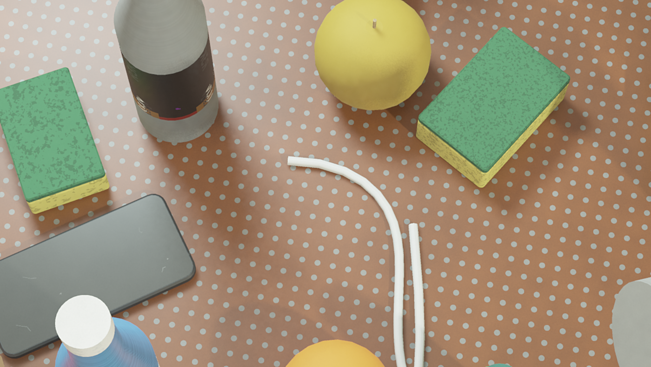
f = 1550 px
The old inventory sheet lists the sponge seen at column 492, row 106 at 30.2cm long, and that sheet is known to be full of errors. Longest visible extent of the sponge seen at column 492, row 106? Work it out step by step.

Depth ≈ 111.5 cm
Endpoints: (444, 159), (540, 53)
Span in the image = √((540 - 444)² + (159 - 53)²) = 143 px
Physical span = depth · span in the image / focal length = 111.5 · 143 / 1550 = 10.3 cm
